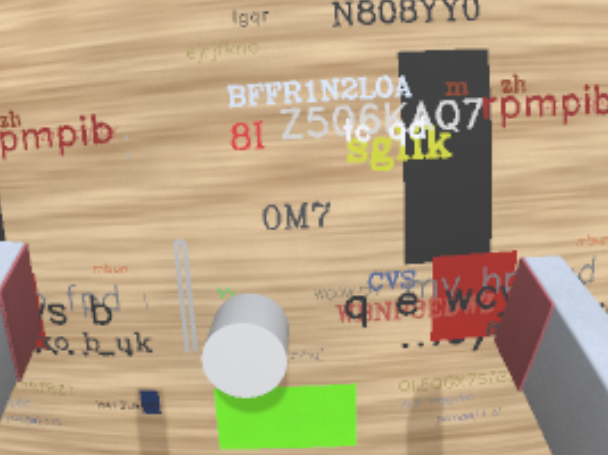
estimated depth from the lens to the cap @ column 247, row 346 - 20.5 centimeters
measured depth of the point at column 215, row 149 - 21.5 centimeters
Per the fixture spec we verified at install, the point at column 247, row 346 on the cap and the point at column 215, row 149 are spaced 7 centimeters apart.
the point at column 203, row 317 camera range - 23.1 centimeters
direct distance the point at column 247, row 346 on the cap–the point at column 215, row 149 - 7 centimeters
